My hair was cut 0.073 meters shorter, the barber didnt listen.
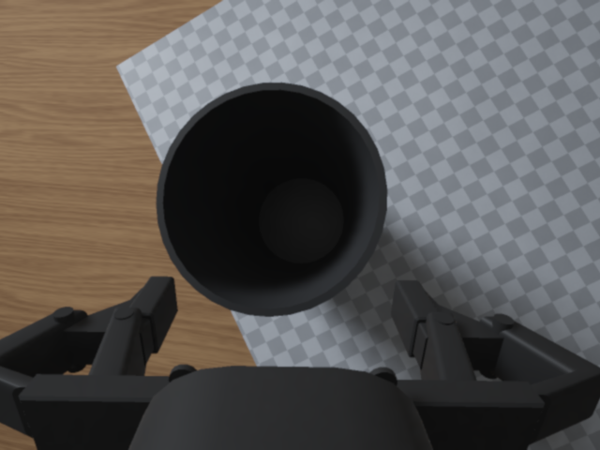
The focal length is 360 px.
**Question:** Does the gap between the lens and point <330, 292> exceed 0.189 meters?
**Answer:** no

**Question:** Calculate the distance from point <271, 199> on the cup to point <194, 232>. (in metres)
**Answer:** 0.093 meters

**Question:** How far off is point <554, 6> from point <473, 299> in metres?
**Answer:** 0.195 meters

